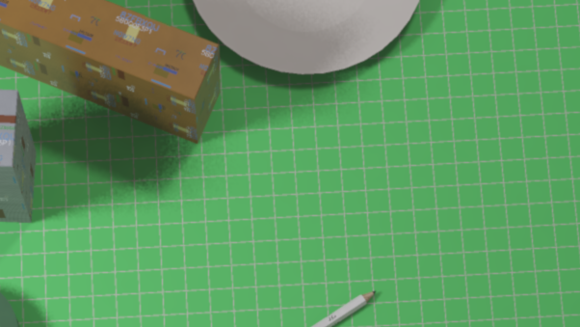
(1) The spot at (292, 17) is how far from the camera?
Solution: I'd say 2.3 meters.
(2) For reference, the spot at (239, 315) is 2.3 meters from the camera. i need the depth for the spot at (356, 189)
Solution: 2.3 meters.
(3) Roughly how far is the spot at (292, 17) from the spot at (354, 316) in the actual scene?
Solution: Straight line: 0.3 meters.
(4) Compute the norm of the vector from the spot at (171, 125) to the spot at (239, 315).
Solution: I get 0.2 meters.
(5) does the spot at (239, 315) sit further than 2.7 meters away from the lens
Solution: No.
